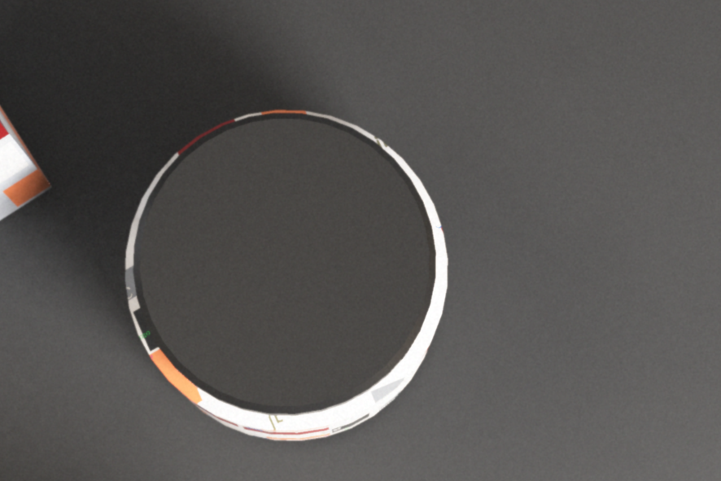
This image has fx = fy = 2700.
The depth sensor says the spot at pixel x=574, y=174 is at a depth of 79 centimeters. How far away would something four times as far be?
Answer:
316 centimeters
